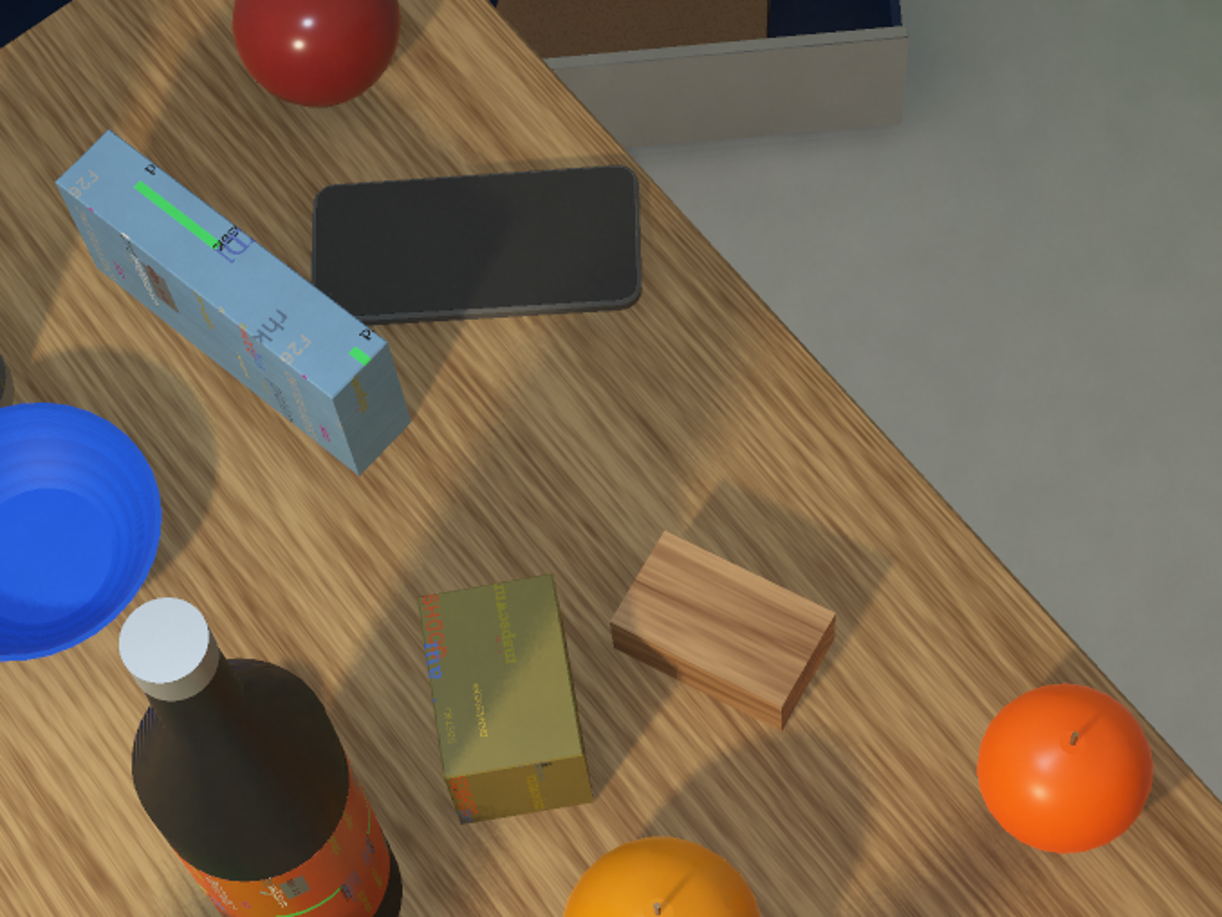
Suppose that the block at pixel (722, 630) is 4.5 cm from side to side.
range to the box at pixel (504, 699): 87.4 cm
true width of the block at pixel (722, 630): 4.5 cm
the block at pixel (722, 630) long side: 7.1 cm
